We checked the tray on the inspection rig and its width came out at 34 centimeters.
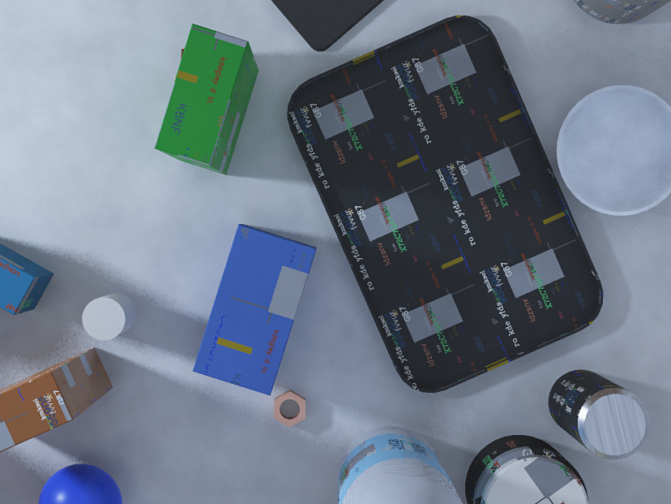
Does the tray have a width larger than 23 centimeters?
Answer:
Yes
